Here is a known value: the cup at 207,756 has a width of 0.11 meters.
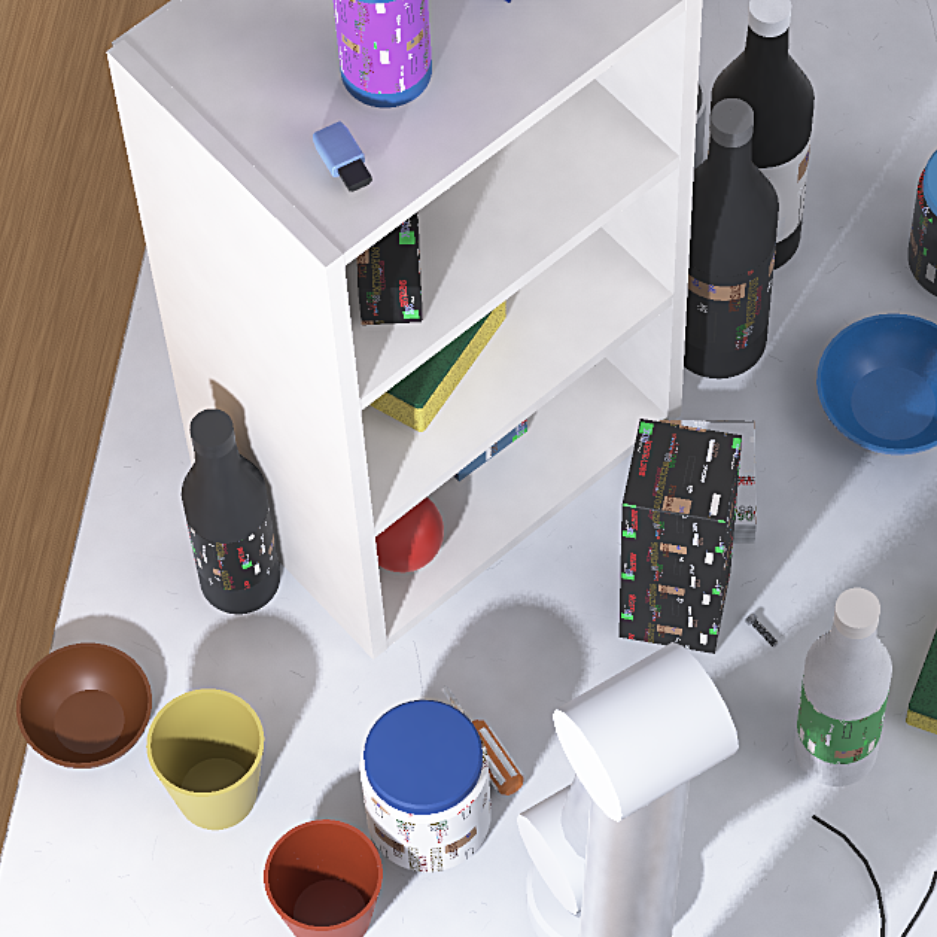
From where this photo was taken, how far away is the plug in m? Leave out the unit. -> 2.8
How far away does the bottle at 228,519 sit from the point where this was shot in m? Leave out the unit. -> 3.27
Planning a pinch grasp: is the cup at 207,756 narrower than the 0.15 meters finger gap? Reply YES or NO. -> YES
